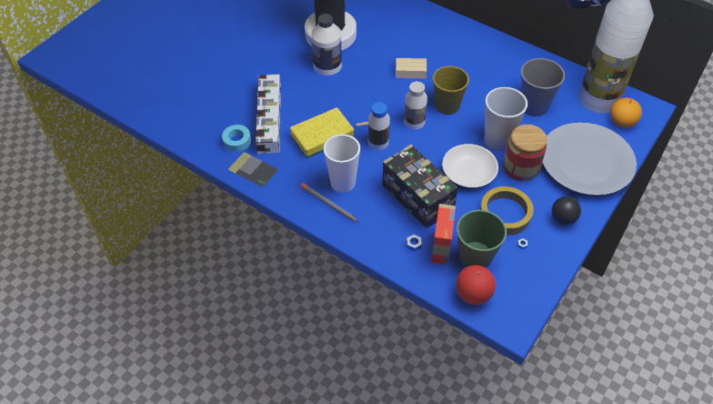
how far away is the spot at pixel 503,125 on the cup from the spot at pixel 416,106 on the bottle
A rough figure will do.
0.2 m
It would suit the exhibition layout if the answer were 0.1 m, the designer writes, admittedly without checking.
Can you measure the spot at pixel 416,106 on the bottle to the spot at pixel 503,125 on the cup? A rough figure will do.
0.2 m
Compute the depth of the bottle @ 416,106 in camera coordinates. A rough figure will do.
1.5 m
